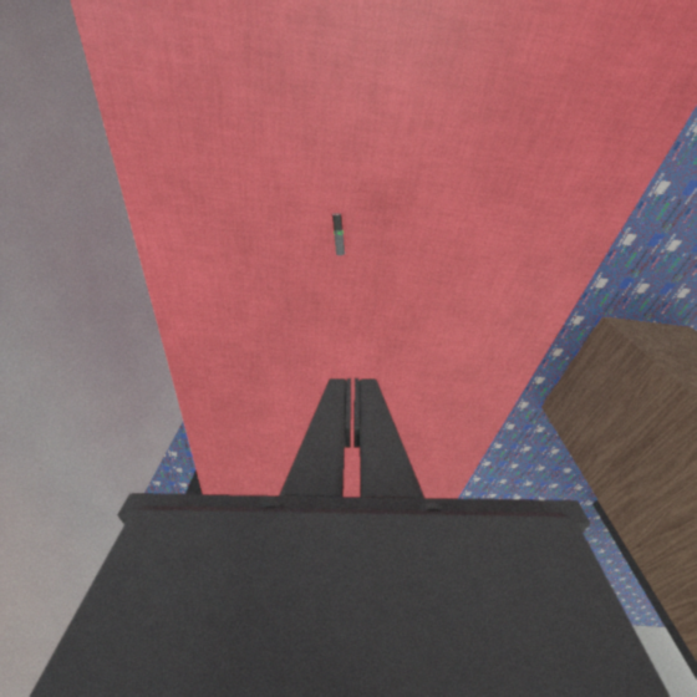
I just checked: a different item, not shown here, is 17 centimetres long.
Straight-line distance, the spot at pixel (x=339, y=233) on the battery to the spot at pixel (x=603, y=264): 138 centimetres.
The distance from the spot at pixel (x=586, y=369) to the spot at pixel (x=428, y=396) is 134 centimetres.
